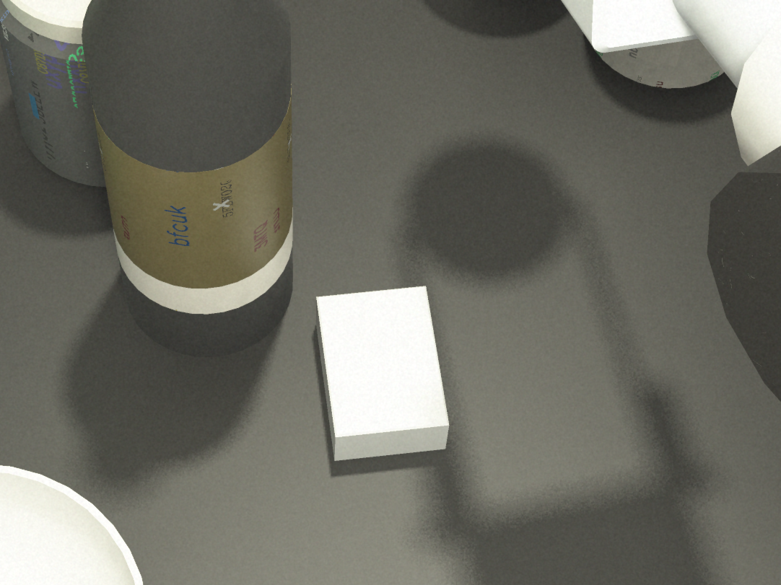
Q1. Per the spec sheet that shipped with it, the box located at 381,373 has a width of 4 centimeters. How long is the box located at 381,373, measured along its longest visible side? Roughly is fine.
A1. 6 centimeters.

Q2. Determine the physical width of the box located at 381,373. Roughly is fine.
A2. 4 centimeters wide.

